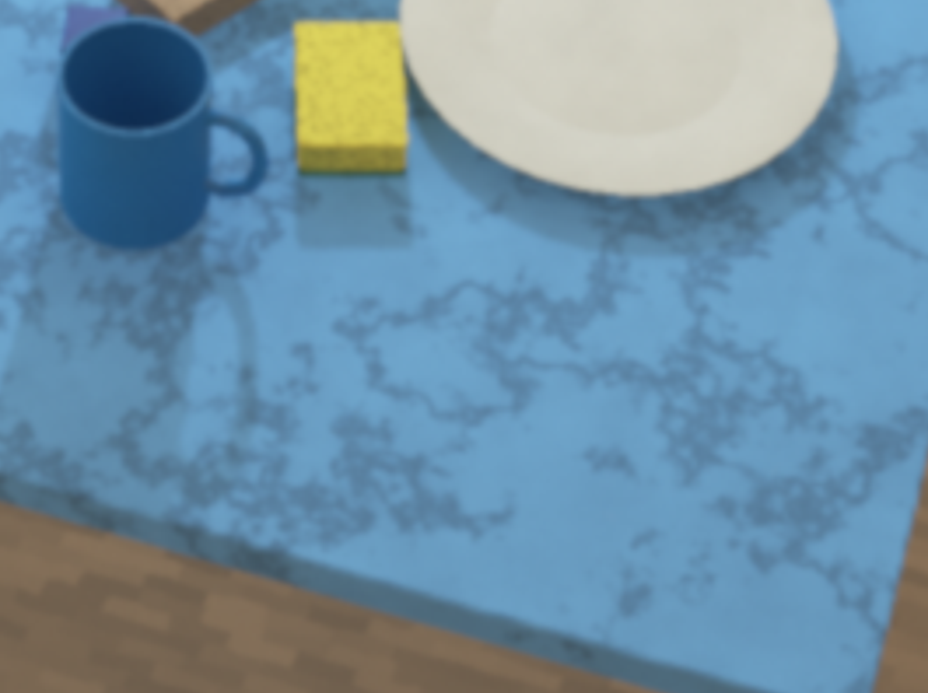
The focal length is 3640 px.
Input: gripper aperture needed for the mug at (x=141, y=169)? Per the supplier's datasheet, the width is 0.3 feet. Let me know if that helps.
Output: No need to estimate: it's 0.3 feet.
